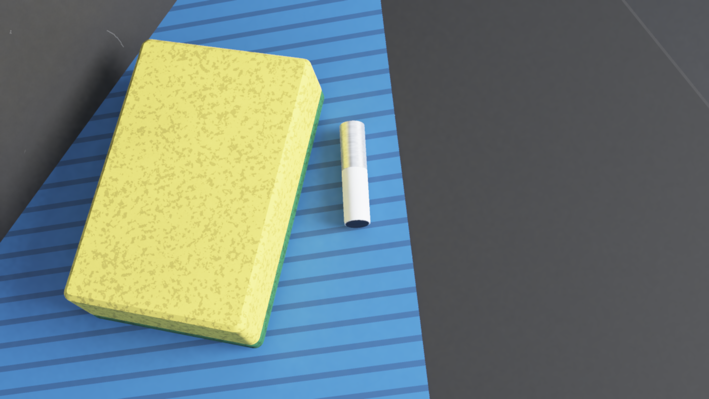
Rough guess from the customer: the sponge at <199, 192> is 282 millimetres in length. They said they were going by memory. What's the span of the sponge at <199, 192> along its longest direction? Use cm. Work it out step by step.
Distance from the camera ~ 41.3 cm
Edge pixels: (160, 330), (230, 49)
Size in the image = sqrt((230 - 160)**2 + (330 - 49)**2) = 290 px
Focal length ~ 1020 px
Physical size = distance from the camera * size in the image / focal length = 41.3 * 290 / 1020 = 11.7 cm
